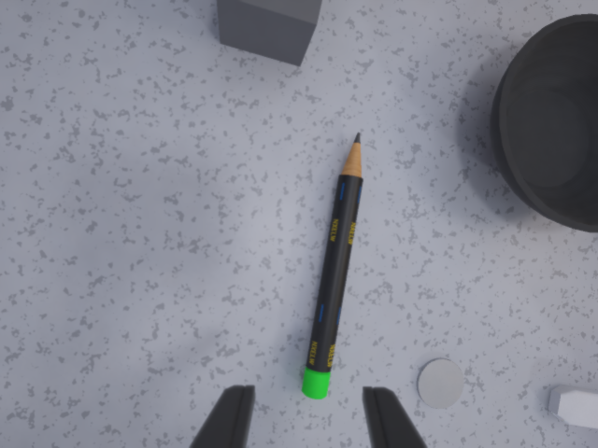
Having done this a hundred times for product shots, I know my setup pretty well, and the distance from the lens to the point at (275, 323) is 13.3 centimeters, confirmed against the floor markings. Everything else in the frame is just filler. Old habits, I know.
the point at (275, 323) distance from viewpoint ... 13.3 centimeters
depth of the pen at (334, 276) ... 12.8 centimeters
